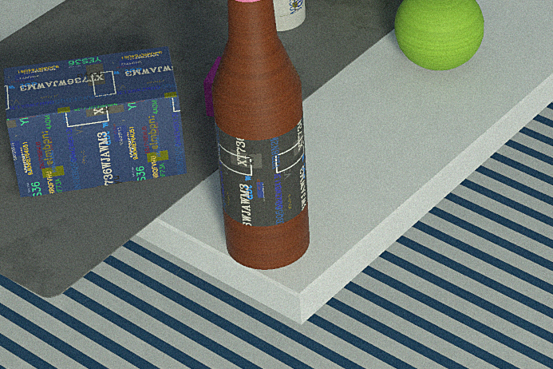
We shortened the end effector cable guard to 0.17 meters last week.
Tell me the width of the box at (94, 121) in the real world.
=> Around 0.12 meters.
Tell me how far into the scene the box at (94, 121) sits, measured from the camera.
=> Around 1.18 meters.
